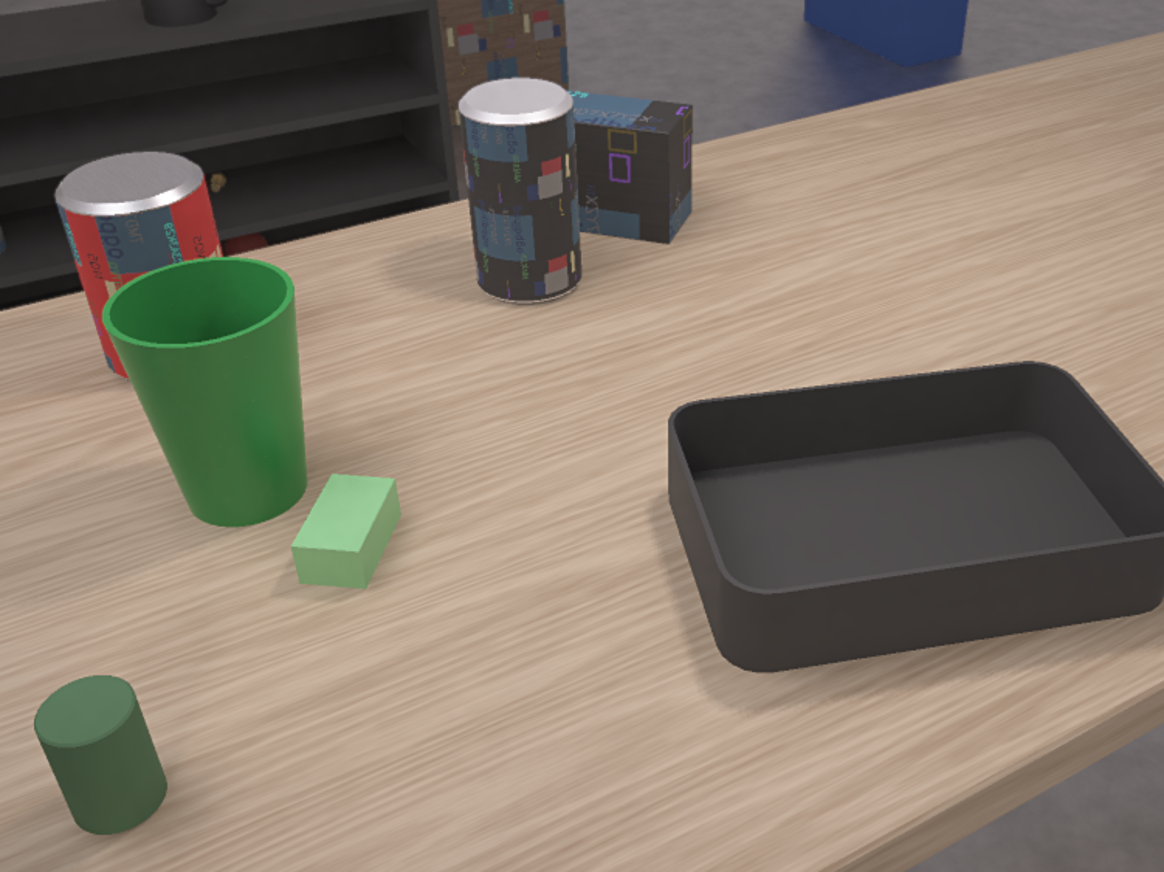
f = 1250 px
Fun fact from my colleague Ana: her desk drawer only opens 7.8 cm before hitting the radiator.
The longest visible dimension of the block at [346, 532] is 6 cm.
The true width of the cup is 7 cm.
